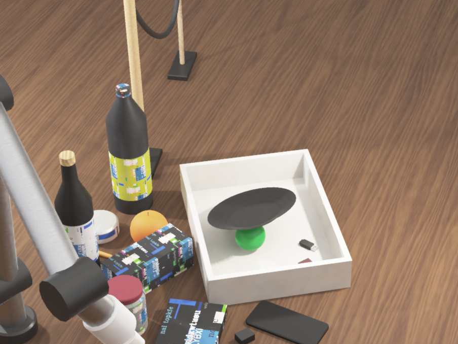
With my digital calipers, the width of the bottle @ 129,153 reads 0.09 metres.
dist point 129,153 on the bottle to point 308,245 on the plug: 0.45 metres
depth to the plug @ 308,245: 2.59 metres
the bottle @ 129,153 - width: 0.09 metres
